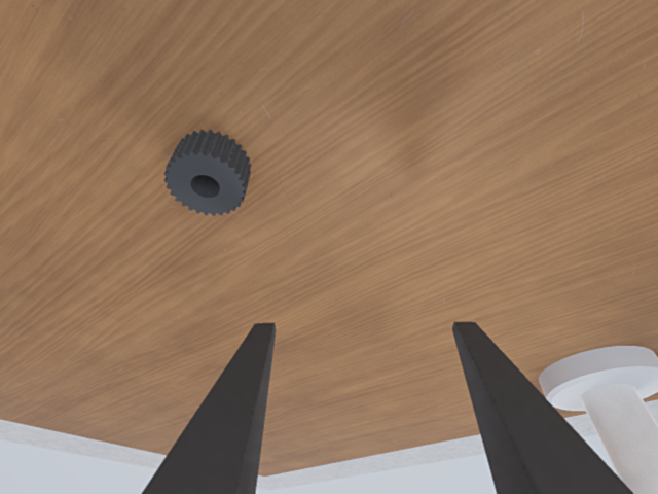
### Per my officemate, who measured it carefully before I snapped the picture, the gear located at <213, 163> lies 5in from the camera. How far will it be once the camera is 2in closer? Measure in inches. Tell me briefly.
That comes to 3in.

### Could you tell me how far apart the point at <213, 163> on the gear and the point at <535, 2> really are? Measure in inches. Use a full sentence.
The vector from the point at <213, 163> on the gear to the point at <535, 2> has a length of 4.5in.

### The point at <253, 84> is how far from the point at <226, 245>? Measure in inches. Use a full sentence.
Measured in 3D, the distance from the point at <226, 245> to the point at <253, 84> is 3.4in.

